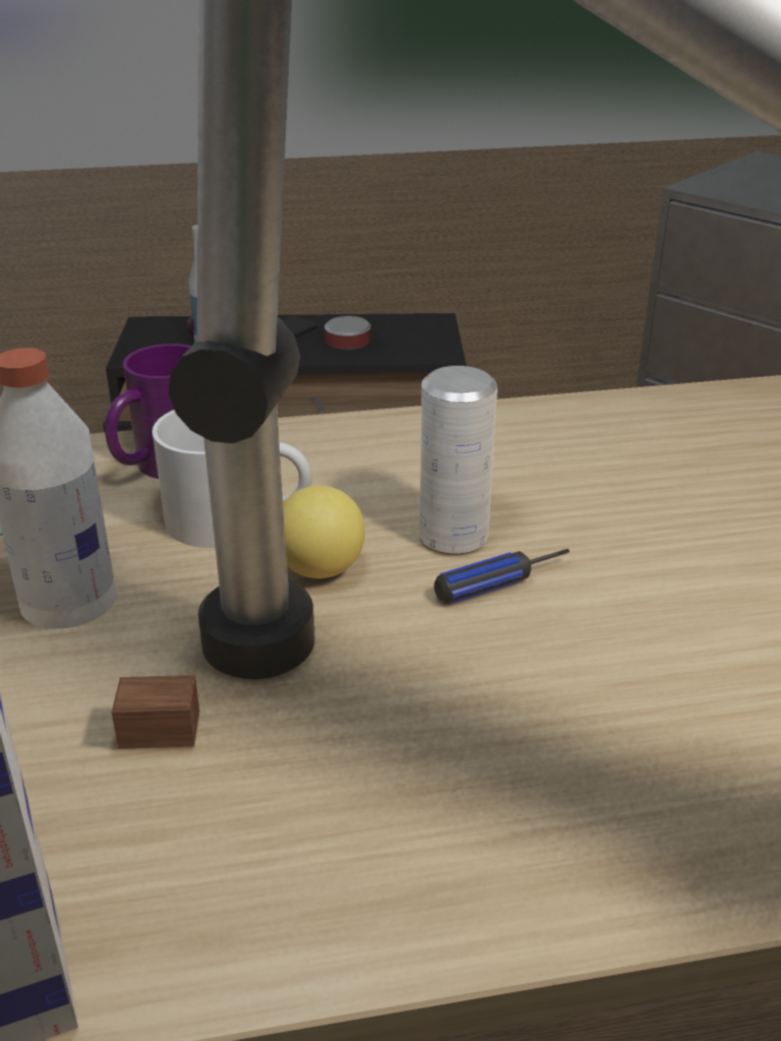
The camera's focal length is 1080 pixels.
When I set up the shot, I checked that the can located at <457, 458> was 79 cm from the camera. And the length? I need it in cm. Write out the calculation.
Distance from the camera ≈ 79.0 cm (your figure)
Edges: (456, 554), (459, 366)
Size in pixels = sqrt((459 - 456)^2 + (554 - 366)^2) = 188 px
Actual size = distance from the camera * size in pixels / focal length = 79.0 * 188 / 1080 = 13.8 cm
